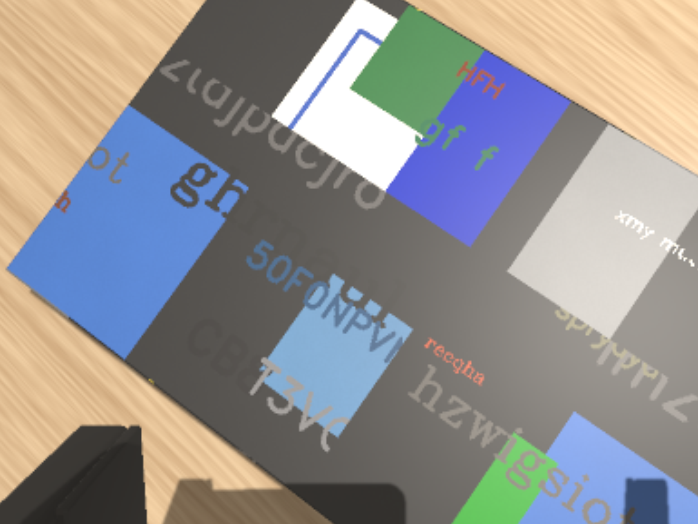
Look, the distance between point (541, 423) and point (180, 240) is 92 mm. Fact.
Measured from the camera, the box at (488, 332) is 163 mm away.
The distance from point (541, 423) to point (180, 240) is 92 mm.
